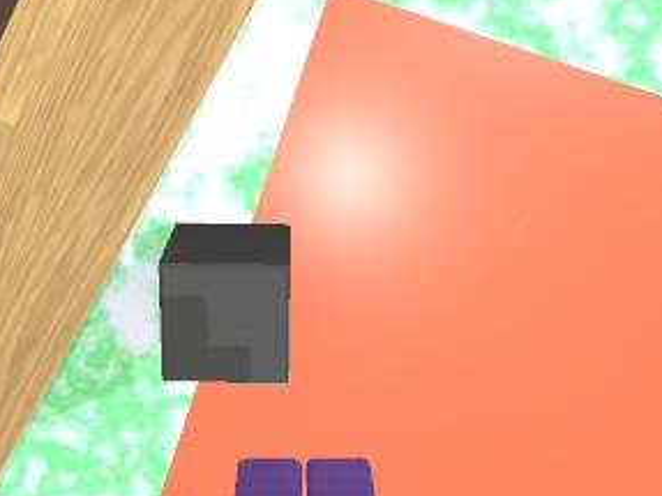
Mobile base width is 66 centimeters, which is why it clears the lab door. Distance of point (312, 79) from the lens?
About 22 centimeters
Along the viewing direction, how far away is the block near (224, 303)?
About 20.5 centimeters
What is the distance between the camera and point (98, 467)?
About 26.4 centimeters
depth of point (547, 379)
About 26.1 centimeters
